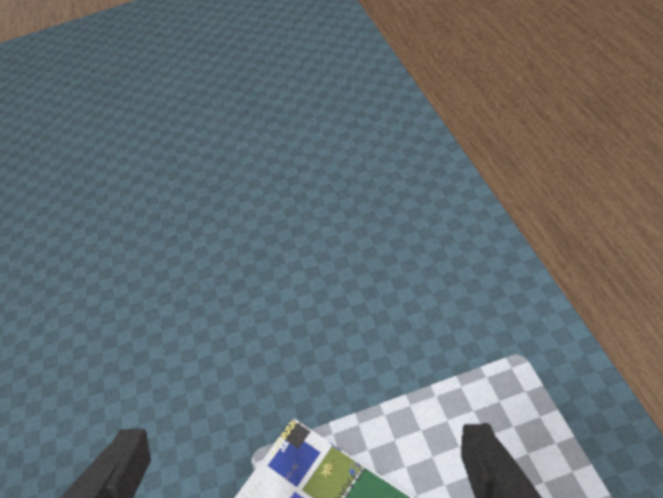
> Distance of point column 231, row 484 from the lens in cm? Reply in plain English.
It's about 37 cm away.
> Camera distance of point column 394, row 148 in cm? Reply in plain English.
I'd say 55.8 cm.
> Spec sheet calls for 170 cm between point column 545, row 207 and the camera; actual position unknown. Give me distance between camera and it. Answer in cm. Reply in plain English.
The camera is 157.3 cm from point column 545, row 207.
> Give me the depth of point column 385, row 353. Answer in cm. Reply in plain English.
41.5 cm, roughly.
